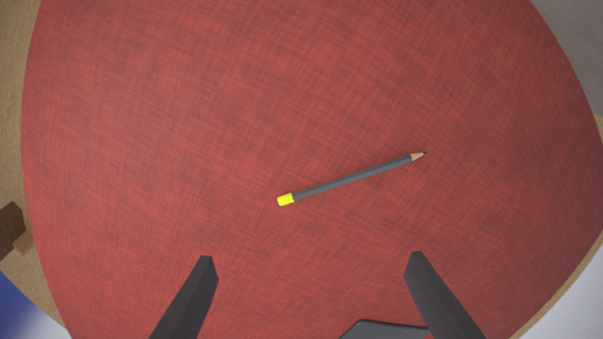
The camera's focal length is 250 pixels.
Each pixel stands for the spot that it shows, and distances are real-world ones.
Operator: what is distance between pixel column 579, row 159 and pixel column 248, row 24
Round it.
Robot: 0.48 meters.
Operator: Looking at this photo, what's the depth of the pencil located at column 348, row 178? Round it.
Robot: 0.22 meters.
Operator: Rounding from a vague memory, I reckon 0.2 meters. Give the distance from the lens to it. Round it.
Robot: 0.22 meters.
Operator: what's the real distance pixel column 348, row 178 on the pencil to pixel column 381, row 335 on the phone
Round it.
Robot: 0.28 meters.
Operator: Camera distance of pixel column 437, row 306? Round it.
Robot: 0.08 meters.
